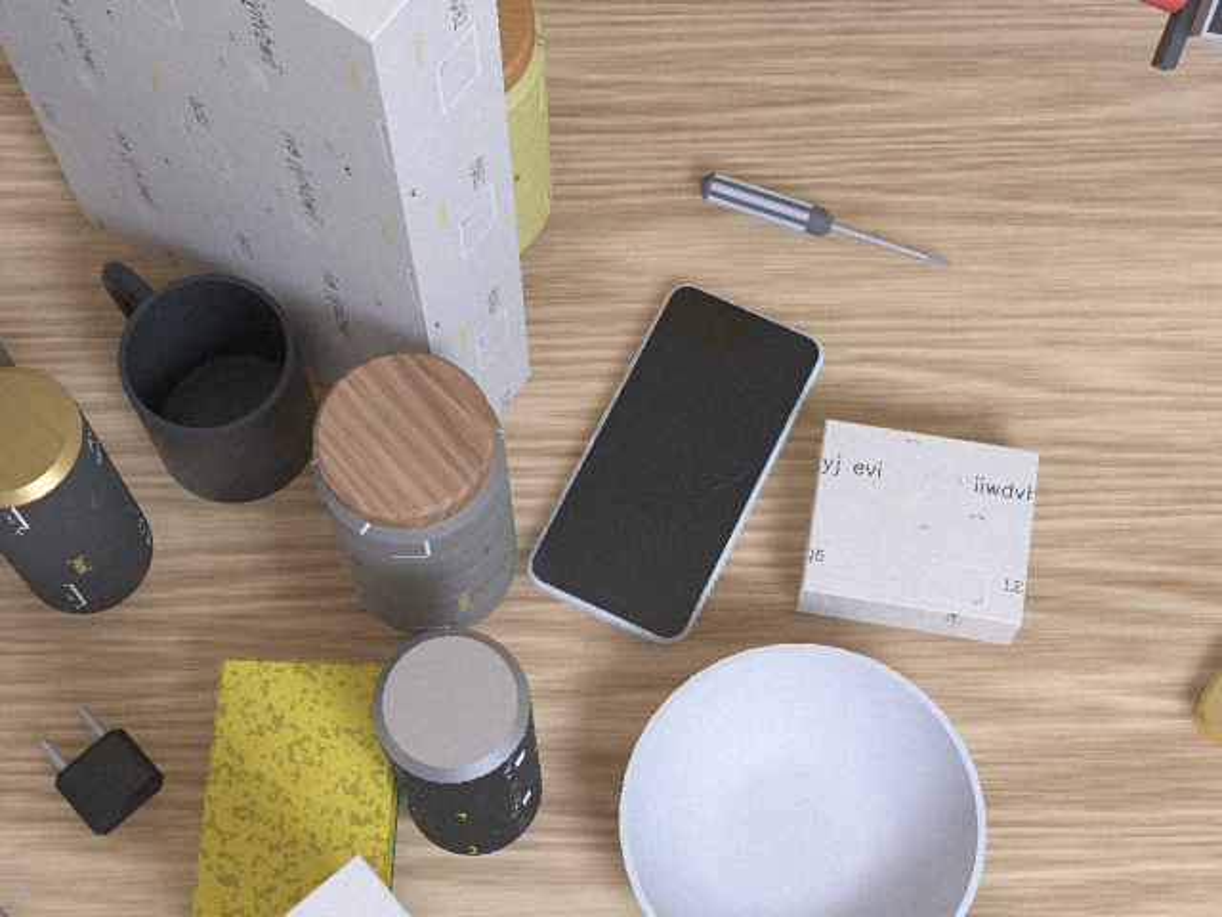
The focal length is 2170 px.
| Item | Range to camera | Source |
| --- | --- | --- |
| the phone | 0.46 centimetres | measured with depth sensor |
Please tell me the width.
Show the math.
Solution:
0.46 centimetres can't be right, so I'll go by the picture.
Depth ~ 88.6 cm
Opposite edges: (598, 424), (754, 501)
Apparent size = sqrt((754 - 598)**2 + (501 - 424)**2) = 174 px
True size = depth * apparent size / focal length = 88.6 * 174 / 2170 = 7.1 cm
